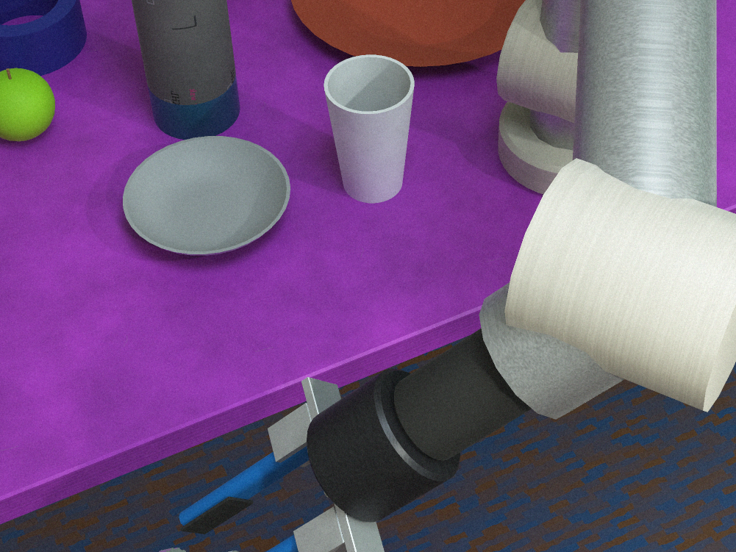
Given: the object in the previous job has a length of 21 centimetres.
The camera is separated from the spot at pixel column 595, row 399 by 207 centimetres.
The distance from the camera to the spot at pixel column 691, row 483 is 197 centimetres.
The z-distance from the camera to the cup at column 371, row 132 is 111 centimetres.
